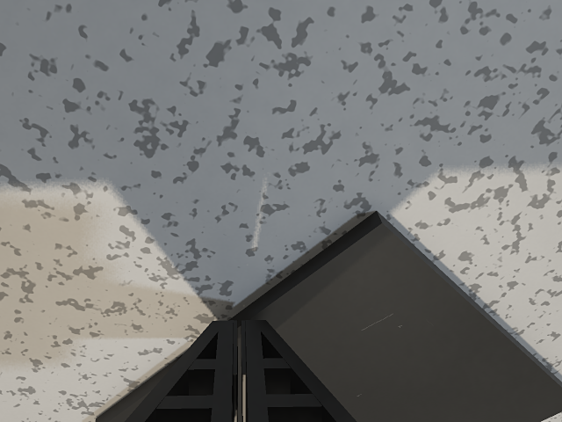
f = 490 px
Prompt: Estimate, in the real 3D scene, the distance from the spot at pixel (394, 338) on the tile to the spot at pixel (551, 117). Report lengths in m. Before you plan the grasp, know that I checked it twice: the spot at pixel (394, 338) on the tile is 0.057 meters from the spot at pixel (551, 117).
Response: 0.057 meters.

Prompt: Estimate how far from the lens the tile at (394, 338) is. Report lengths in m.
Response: Approximately 0.116 meters.

